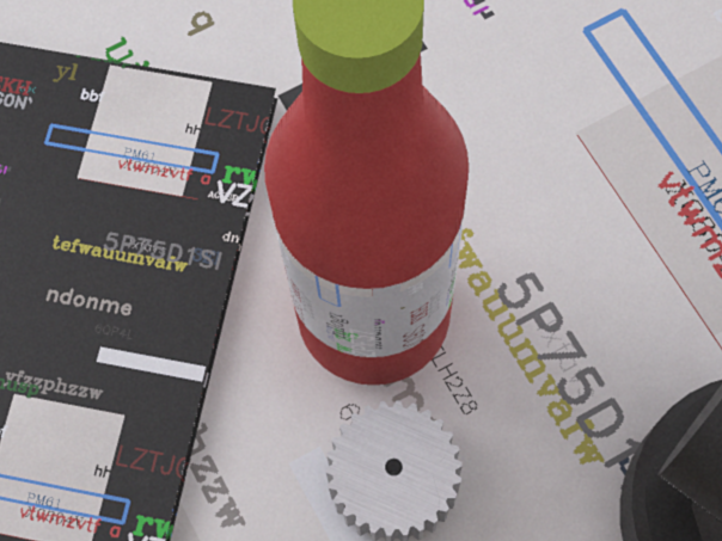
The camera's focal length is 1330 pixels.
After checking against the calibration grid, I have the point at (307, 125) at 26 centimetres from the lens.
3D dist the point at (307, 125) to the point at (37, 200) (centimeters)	15.8
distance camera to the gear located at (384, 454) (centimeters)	35.5
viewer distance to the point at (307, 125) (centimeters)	26
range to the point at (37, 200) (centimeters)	39.3
